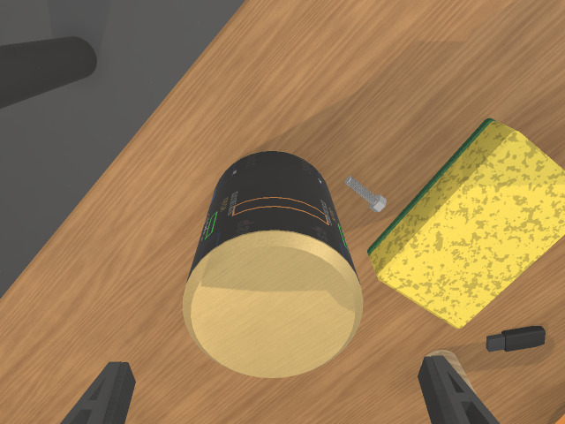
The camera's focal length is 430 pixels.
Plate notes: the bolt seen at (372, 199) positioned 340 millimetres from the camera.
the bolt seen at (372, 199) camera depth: 340 millimetres
